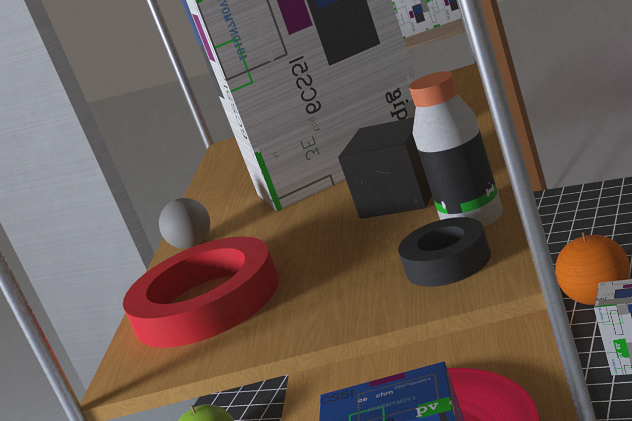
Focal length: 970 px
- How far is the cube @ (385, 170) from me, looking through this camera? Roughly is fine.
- ~73 centimetres
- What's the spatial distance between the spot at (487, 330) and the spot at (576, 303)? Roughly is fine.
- ~11 centimetres
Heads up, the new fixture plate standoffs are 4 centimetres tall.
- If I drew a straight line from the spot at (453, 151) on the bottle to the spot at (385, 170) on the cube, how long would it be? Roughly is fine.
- ~9 centimetres
